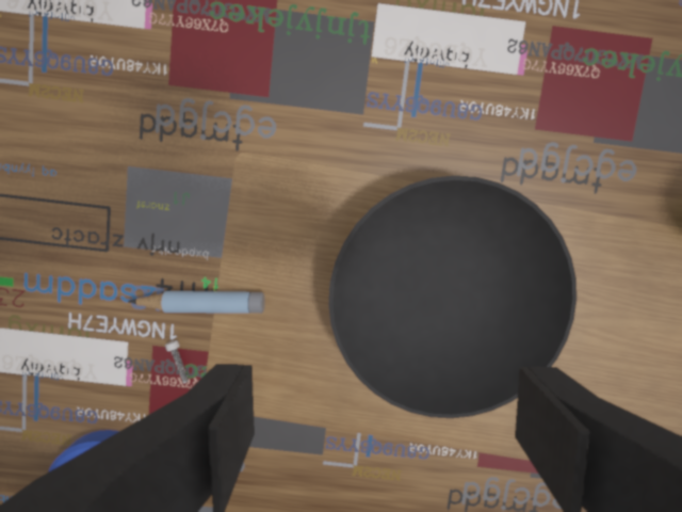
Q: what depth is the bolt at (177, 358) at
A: 34.3 centimetres
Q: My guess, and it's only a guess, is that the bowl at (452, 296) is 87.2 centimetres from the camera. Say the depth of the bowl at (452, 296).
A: 33.9 centimetres
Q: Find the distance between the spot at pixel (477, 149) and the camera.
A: 32.8 centimetres
